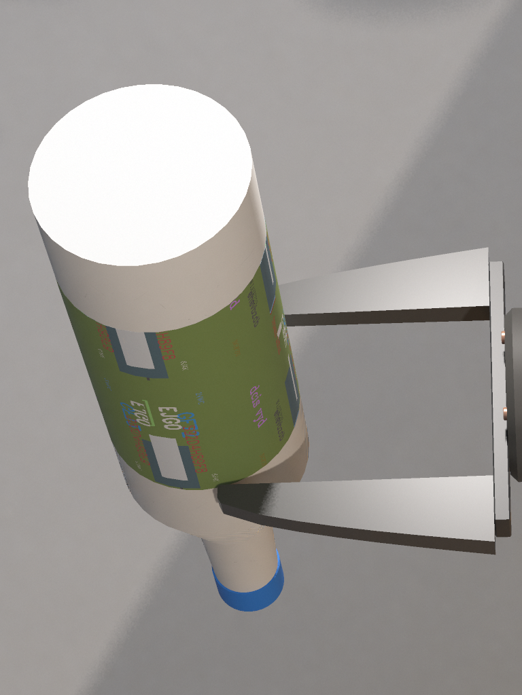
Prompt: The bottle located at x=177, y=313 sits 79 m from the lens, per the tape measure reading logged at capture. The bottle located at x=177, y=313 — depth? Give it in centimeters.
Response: Roughly 79 centimeters. The 79 m figure must have the wrong number or unit.

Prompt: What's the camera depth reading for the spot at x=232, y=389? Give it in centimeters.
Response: ~84 centimeters

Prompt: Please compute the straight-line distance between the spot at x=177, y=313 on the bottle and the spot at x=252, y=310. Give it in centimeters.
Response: ~4 centimeters

